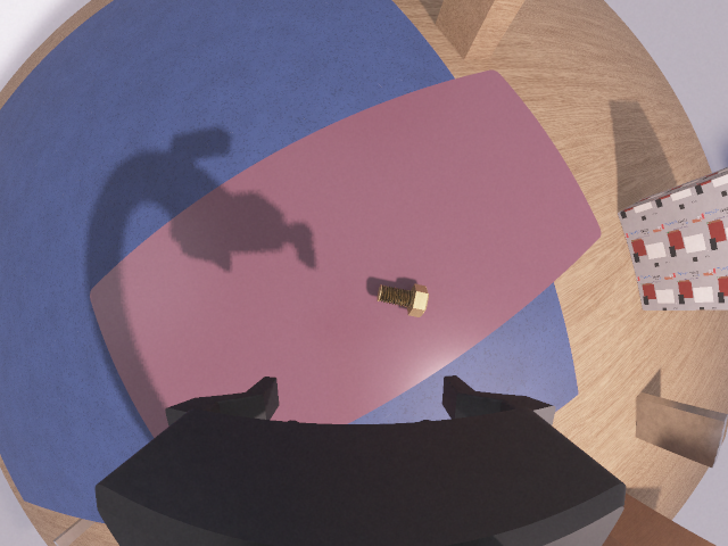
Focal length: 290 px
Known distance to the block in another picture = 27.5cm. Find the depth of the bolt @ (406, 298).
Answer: Approximately 24.3cm.
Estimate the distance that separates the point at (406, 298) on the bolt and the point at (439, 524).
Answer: Approximately 21.7cm.
